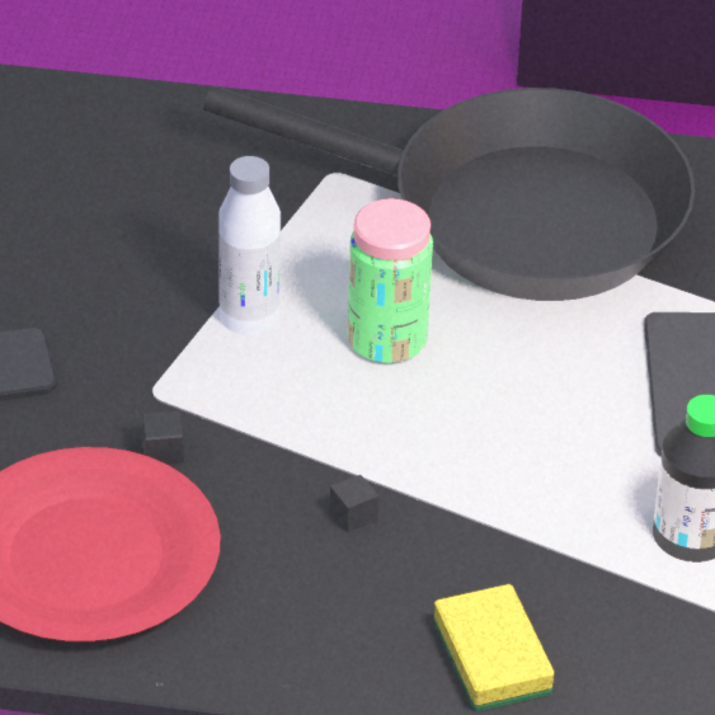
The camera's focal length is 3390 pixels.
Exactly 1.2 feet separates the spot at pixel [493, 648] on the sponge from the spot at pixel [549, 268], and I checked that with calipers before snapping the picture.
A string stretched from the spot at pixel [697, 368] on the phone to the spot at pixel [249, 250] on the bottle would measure 1 foot.
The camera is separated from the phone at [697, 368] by 7.3 feet.
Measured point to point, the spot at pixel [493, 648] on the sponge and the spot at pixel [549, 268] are 1.2 feet apart.
